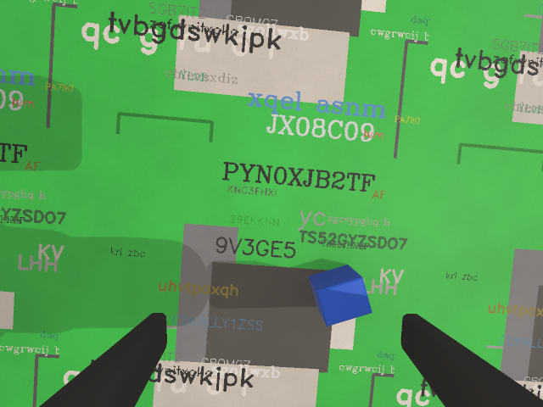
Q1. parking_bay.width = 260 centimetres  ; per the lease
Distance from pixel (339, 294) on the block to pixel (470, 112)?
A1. 13 centimetres.

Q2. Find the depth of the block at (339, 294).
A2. 15 centimetres.

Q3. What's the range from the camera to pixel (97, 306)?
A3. 17 centimetres.

